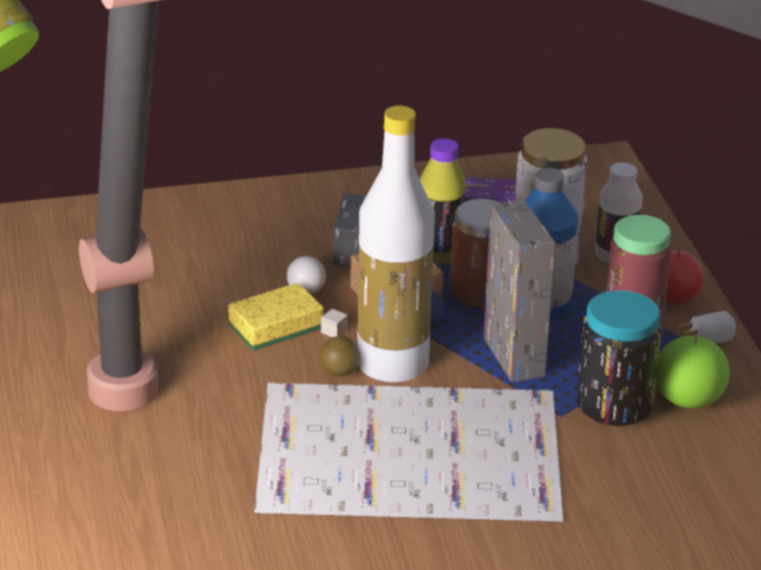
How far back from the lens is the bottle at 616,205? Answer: 2.47 metres
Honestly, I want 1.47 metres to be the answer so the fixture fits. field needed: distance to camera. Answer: 2.47 metres
